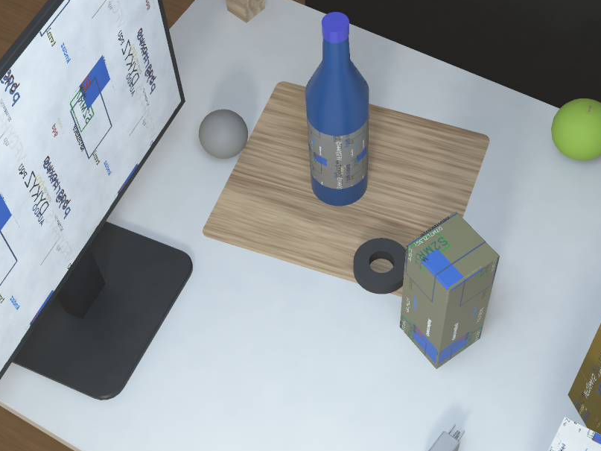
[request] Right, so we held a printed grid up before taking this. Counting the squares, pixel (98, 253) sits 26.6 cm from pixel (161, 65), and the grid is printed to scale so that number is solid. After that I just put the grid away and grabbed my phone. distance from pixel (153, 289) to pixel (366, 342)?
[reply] 27.6 cm
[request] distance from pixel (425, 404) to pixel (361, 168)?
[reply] 30.9 cm
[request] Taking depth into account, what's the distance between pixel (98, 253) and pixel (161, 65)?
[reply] 26.6 cm
